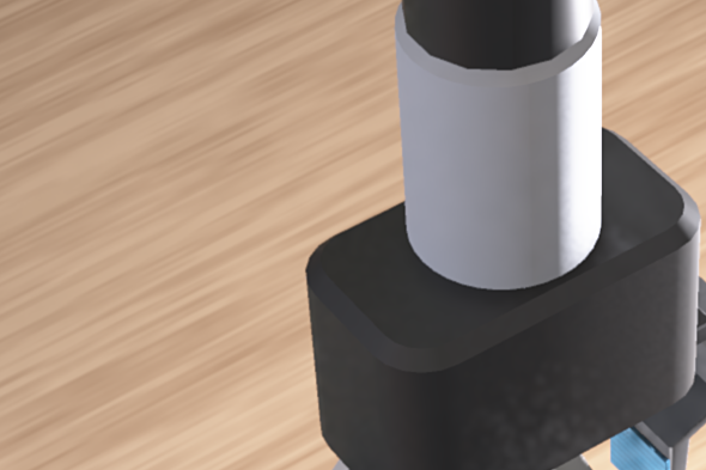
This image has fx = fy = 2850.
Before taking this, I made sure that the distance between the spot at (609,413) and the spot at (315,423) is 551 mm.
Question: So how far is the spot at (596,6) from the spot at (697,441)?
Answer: 640 mm

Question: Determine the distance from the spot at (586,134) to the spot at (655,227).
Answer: 54 mm

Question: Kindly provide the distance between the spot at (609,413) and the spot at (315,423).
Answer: 551 mm

